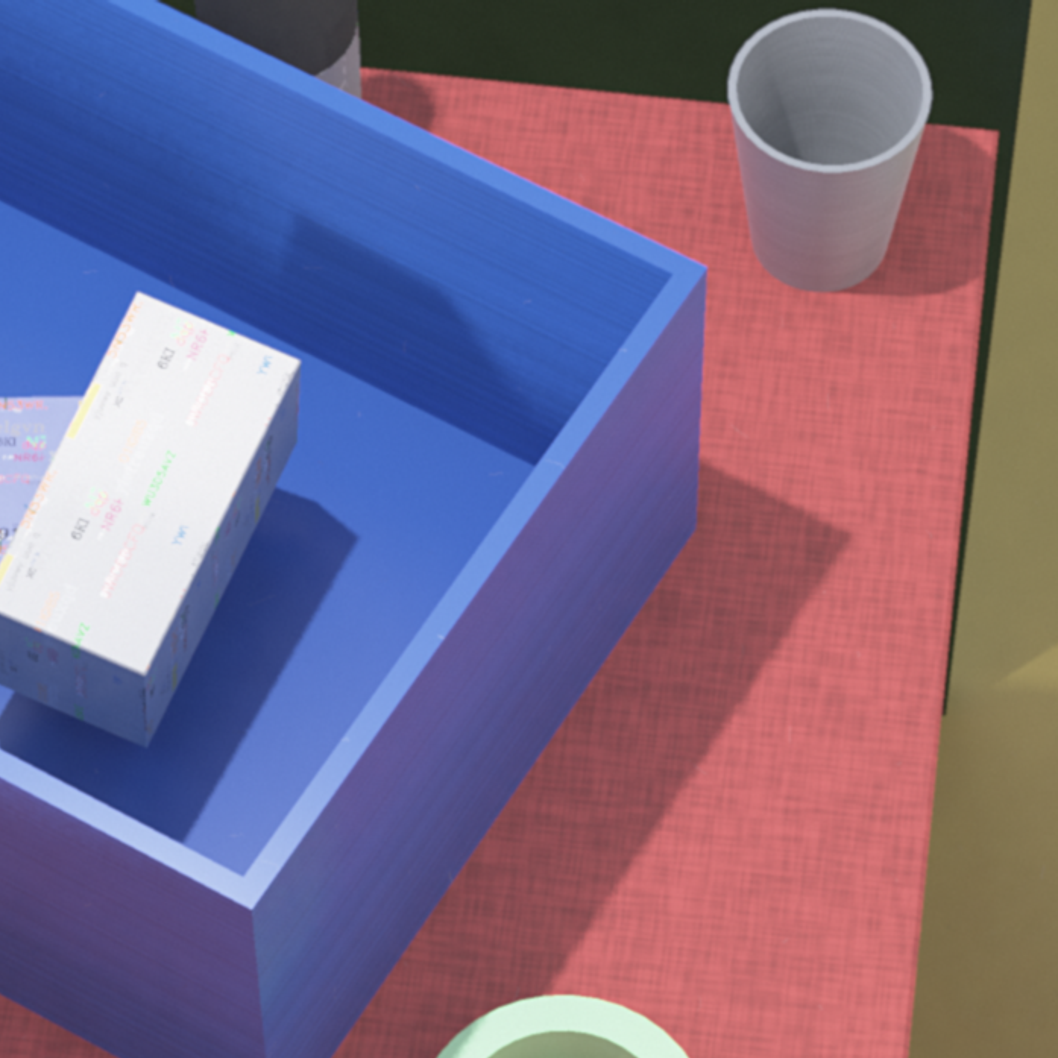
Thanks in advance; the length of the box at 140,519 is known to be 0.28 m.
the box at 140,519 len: 0.28 m.
